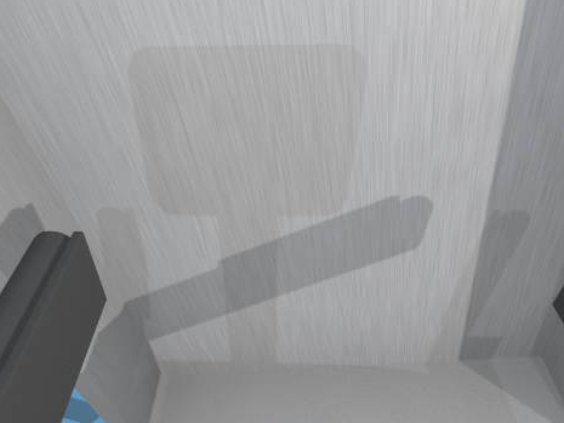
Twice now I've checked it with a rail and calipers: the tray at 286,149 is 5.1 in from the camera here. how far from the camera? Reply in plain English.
It's 5.1 in.
